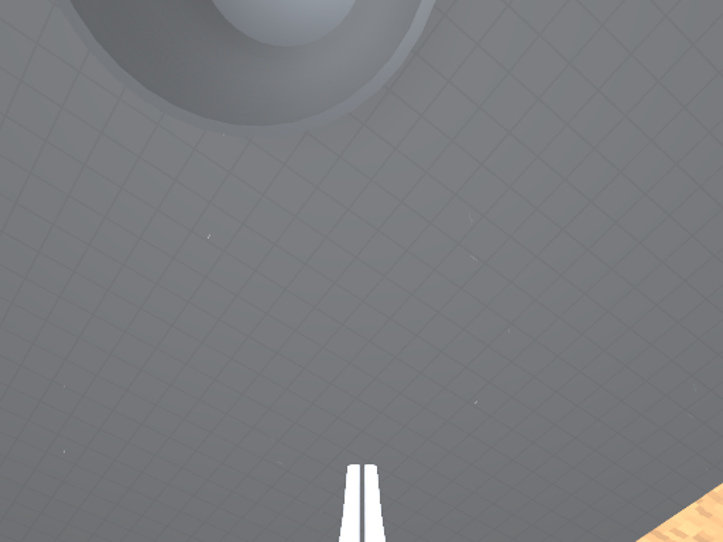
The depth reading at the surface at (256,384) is 11 inches.
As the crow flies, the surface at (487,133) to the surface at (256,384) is 6 inches.
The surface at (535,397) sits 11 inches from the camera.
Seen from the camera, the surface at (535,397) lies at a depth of 11 inches.
